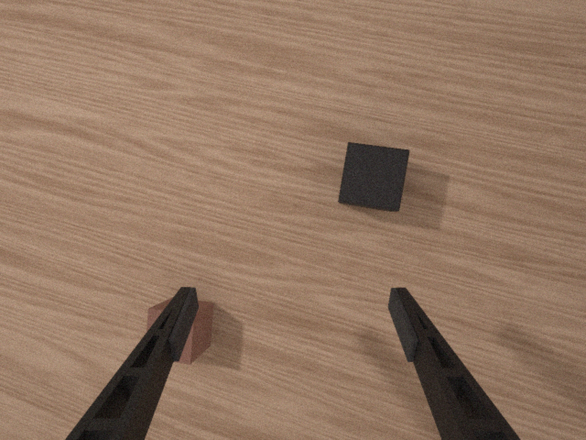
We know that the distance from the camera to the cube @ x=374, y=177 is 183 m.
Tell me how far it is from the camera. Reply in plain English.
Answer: It looks closer to 183mm, so I'd double-check that 183 m.
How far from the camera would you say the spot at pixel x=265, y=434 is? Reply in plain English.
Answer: About 230mm from the camera.
